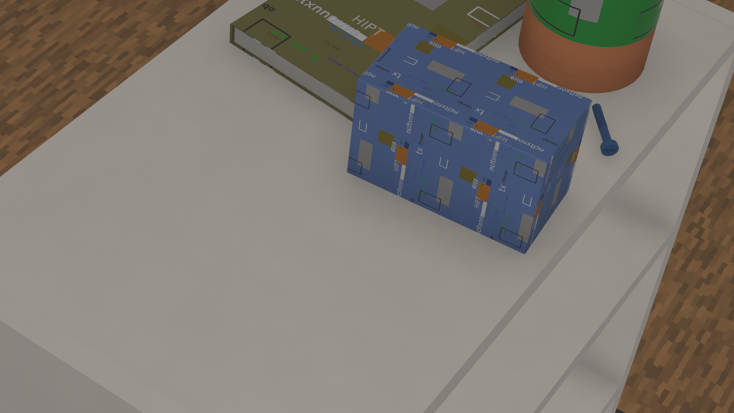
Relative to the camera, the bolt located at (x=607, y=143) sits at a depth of 957 mm.
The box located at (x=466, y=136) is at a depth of 862 mm.
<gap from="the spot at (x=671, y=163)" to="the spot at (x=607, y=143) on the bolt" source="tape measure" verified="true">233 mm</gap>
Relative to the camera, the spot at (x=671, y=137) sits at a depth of 1161 mm.
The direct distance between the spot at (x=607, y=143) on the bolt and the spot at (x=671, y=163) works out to 233 mm.
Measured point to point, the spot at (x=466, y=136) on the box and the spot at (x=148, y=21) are 2311 mm apart.
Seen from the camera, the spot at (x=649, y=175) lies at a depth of 1196 mm.
